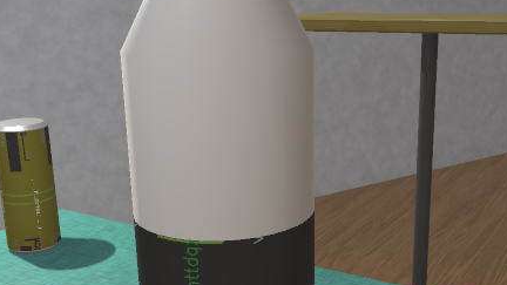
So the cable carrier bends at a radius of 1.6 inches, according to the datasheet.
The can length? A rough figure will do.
Around 5 inches long.
